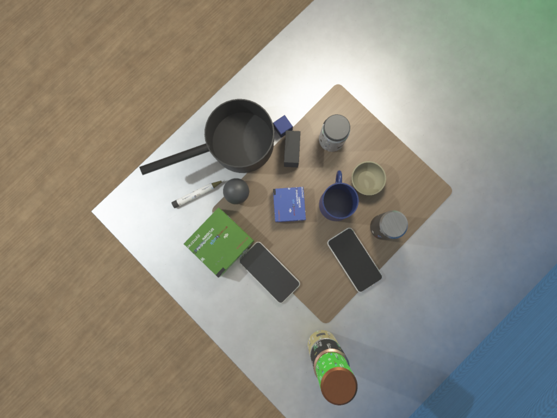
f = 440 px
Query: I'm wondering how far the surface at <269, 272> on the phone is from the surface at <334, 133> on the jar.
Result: 0.384 meters
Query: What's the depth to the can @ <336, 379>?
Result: 0.785 meters
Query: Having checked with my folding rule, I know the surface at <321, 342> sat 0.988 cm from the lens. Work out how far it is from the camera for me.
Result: Roughly 0.988 meters. The 0.988 cm figure must have the wrong number or unit.
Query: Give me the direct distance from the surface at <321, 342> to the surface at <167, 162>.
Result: 0.547 meters
